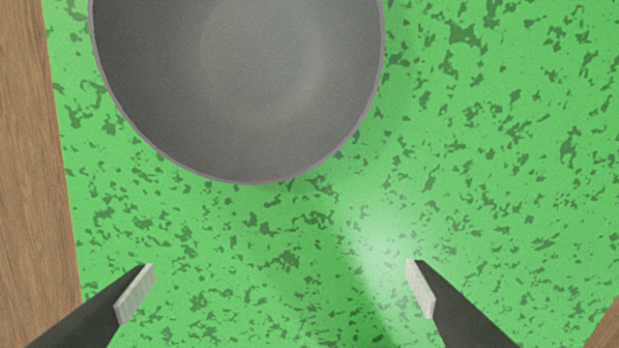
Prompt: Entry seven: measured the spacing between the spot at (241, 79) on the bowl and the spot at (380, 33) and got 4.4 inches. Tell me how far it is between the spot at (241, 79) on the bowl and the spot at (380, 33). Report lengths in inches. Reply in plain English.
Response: I get 4.4 inches.

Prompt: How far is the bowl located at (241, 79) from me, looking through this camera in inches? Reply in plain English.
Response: It's 9.1 inches away.

